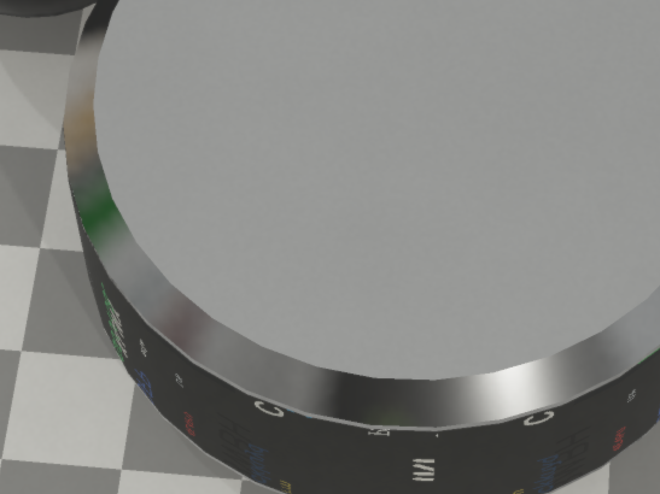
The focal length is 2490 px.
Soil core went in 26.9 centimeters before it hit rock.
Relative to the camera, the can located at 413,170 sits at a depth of 29.2 centimeters.
